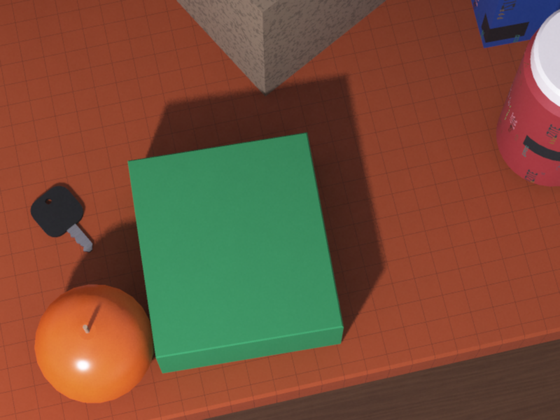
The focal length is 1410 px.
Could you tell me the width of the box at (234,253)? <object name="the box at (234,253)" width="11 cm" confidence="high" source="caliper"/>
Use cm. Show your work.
True size ≈ 11.0 cm (as stated)
Answer: 11.0 cm
